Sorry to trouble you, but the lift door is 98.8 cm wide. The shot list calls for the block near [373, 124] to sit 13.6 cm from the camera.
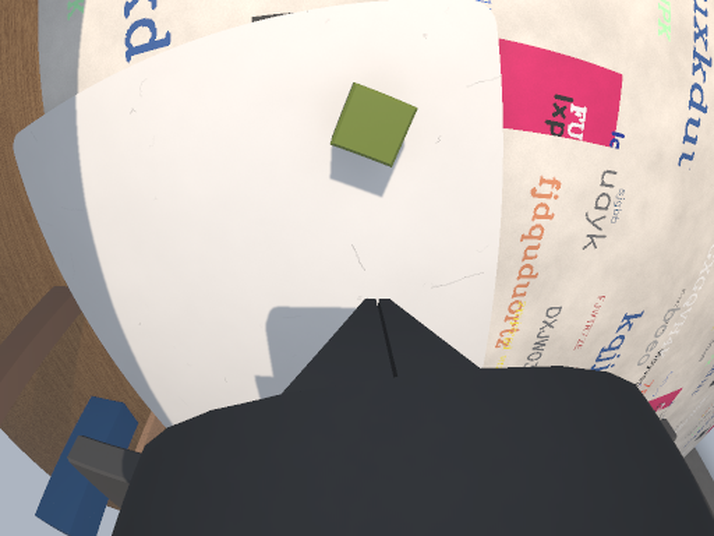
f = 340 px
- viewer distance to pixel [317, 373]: 6.1 cm
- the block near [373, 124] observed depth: 11.2 cm
